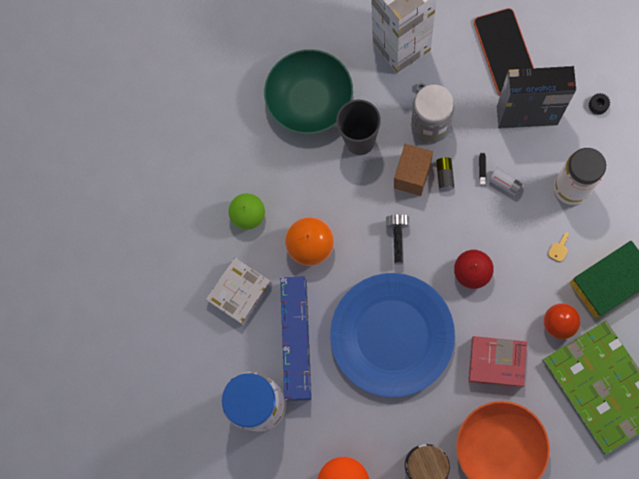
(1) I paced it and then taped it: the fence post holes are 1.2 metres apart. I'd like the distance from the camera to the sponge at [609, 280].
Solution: 1.55 metres
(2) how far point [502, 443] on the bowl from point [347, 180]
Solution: 0.49 metres
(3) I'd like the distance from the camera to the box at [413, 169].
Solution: 1.59 metres
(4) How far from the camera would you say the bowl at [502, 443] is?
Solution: 1.55 metres
